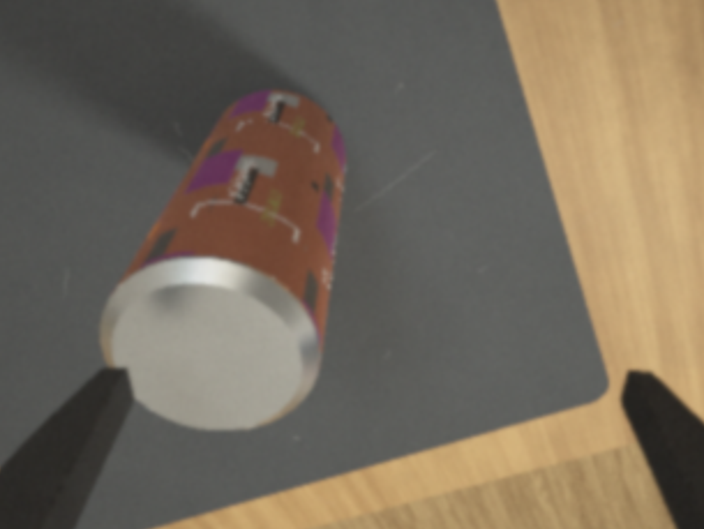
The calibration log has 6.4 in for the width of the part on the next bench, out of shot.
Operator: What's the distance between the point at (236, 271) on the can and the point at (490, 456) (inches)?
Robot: 10.2
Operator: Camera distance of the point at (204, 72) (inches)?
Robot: 10.3
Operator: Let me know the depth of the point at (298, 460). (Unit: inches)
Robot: 14.6
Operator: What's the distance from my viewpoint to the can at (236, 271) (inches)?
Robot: 6
